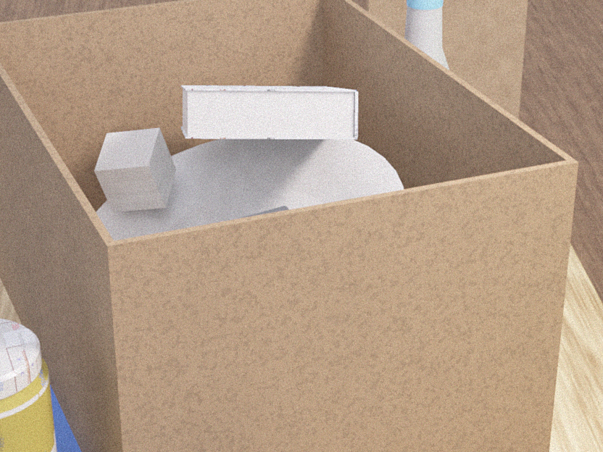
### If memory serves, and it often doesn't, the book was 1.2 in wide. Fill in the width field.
roughly 1.4 in

